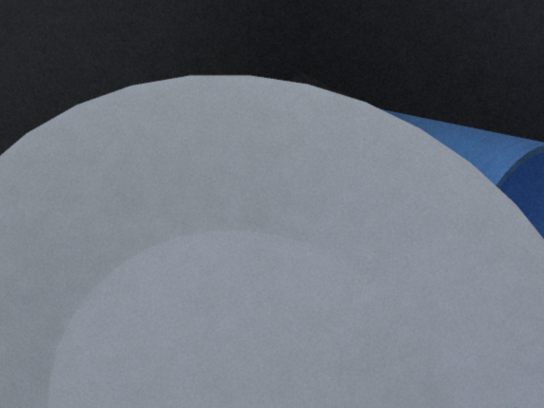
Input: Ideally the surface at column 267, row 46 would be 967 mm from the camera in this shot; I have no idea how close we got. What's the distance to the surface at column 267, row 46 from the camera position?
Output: Roughly 1125 mm
